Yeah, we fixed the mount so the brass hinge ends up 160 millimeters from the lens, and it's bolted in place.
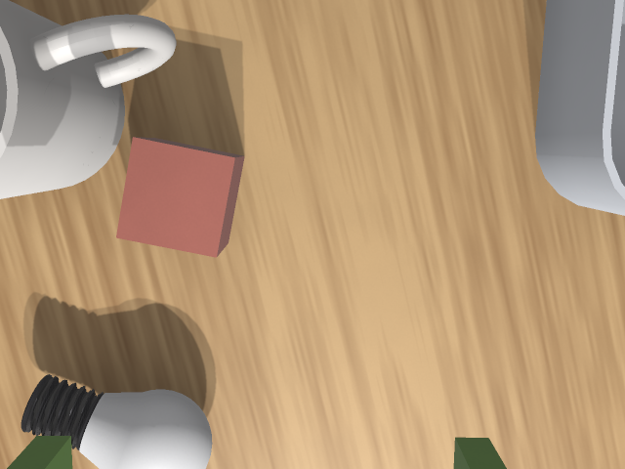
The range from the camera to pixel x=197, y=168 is 262 millimeters.
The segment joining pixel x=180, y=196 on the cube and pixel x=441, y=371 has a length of 145 millimeters.
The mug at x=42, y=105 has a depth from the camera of 207 millimeters.
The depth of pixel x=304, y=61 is 296 millimeters.
